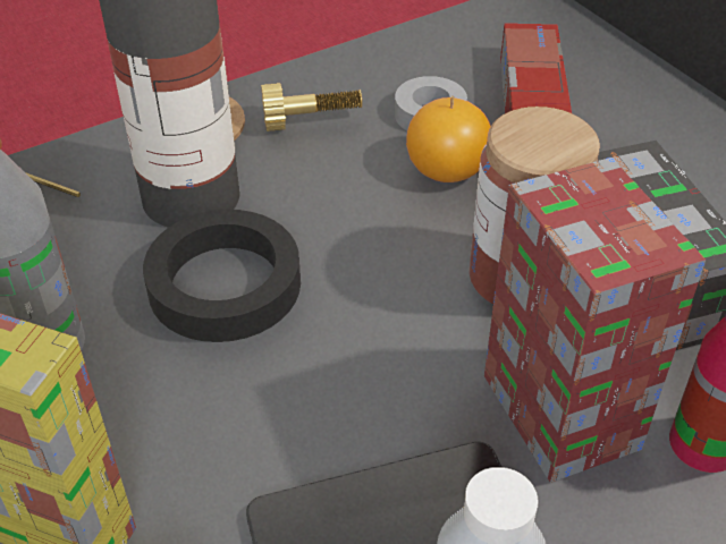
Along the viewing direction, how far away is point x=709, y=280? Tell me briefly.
Somewhere near 0.619 metres.
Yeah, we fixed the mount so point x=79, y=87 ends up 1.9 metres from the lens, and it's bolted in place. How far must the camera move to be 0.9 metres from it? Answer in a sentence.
Going by the figure you gave, it's 1 metre.
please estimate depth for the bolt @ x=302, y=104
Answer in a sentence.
That's 0.803 metres.
